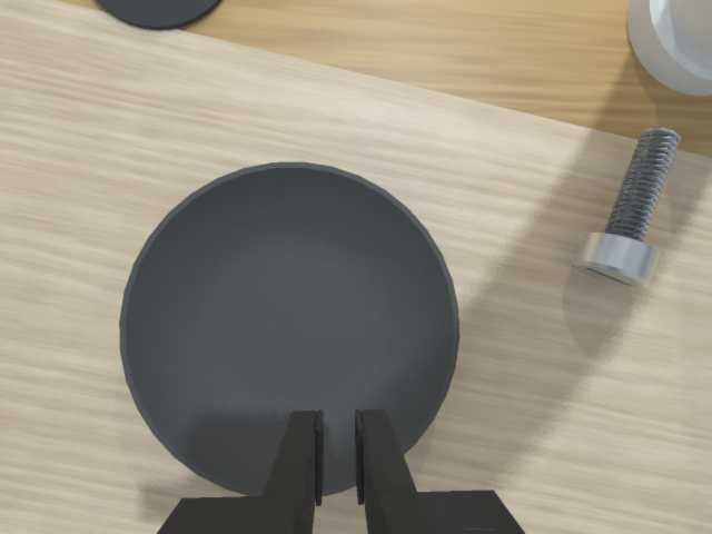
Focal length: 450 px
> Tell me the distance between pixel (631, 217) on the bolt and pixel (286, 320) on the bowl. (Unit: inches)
7.6 in
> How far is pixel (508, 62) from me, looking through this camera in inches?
10.5 in
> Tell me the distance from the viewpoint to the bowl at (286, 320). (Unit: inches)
9.9 in
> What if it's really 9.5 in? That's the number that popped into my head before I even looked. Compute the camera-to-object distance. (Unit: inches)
9.9 in
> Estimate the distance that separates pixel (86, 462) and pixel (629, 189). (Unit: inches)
13.1 in
